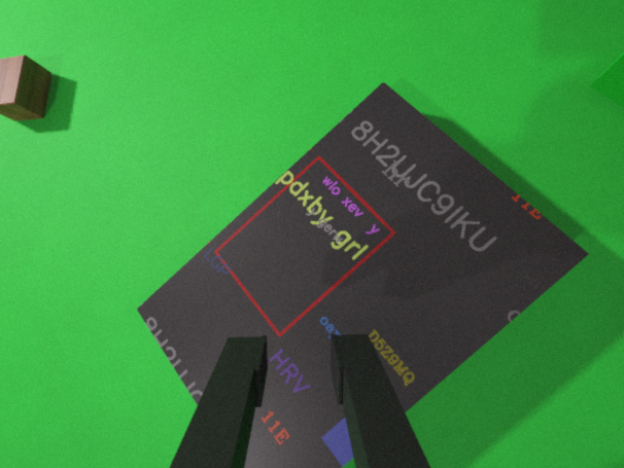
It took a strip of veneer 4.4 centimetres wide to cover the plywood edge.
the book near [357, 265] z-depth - 14.8 centimetres
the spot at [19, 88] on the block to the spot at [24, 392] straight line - 21.2 centimetres
